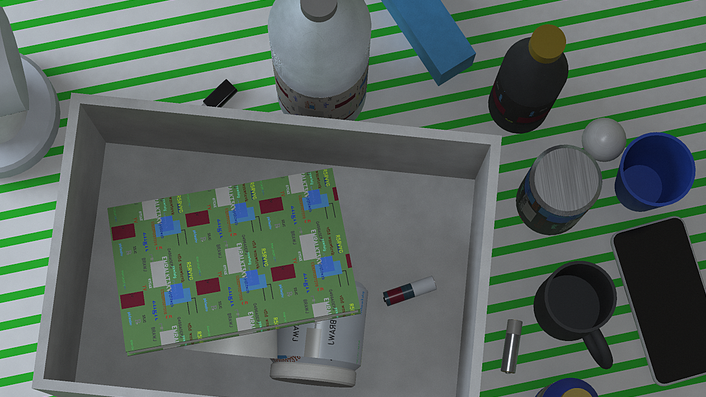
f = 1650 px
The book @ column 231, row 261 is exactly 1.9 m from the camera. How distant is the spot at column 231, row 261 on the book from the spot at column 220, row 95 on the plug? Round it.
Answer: 0.3 m
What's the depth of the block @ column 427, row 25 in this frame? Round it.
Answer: Depth: 2.1 m.
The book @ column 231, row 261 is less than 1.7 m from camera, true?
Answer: no
